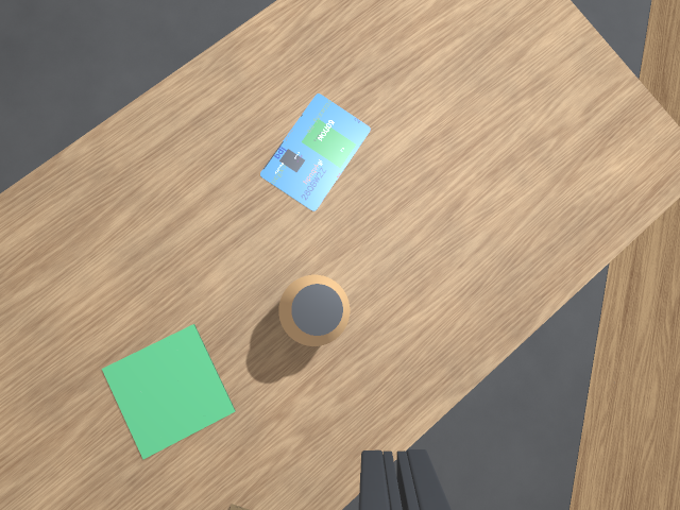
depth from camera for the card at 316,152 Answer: 40.8 cm
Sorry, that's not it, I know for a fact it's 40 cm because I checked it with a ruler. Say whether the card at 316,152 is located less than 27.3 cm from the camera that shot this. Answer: no
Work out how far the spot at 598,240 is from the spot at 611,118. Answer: 10.8 cm
